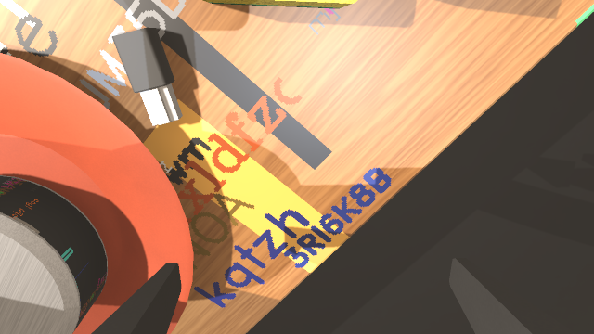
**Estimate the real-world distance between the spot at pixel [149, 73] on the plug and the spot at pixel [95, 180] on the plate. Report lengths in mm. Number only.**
61

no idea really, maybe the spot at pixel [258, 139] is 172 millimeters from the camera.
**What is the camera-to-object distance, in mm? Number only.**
169

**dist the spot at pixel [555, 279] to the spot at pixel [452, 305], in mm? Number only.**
325

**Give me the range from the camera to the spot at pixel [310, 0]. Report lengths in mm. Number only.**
118

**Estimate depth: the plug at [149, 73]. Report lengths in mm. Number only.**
144

